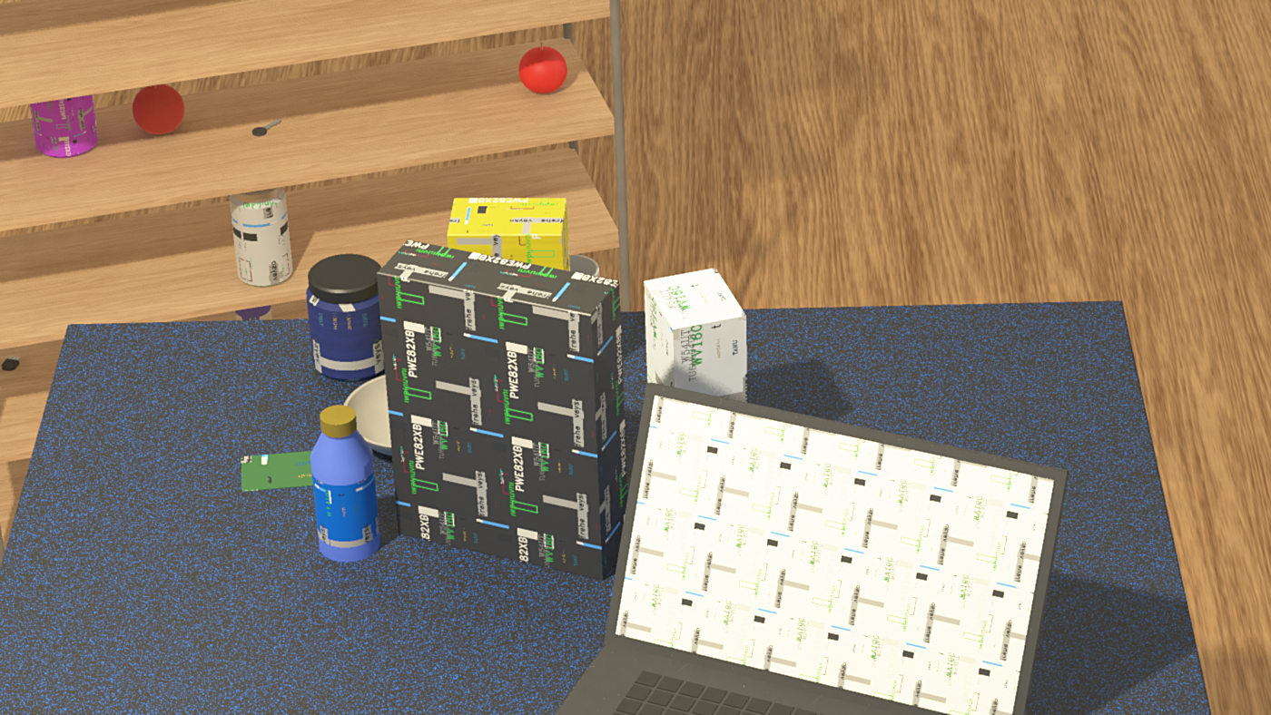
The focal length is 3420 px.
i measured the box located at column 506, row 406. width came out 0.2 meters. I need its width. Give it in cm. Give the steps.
Physical span = 20.0 cm (as stated)
No estimate is needed, so the answer is 20.0 cm.
